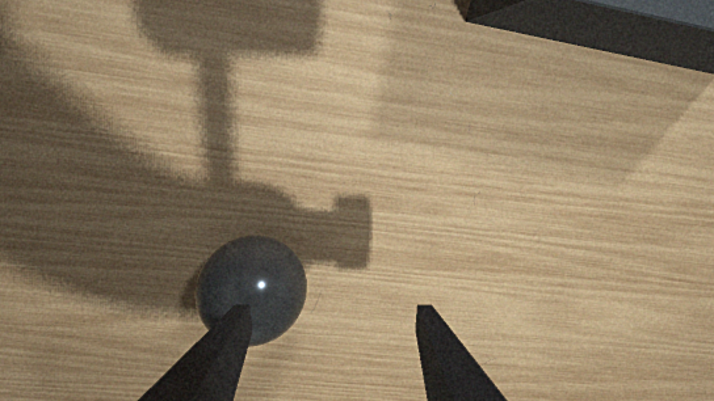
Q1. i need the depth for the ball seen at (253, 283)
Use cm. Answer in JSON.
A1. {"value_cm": 19.1}

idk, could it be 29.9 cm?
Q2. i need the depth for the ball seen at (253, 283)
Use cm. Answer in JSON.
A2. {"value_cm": 19.1}

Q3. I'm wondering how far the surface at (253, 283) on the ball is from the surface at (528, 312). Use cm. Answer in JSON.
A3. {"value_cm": 21.5}

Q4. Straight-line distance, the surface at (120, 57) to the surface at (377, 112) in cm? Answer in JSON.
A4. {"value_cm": 15.3}

